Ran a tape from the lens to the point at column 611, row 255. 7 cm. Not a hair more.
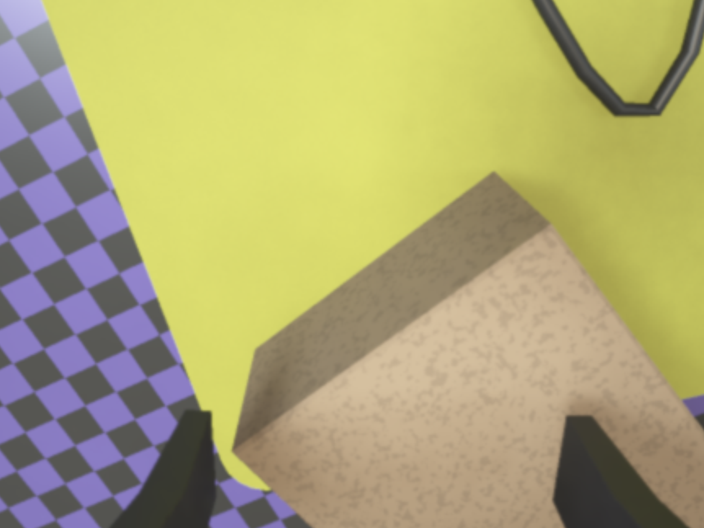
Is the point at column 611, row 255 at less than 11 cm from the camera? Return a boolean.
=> True
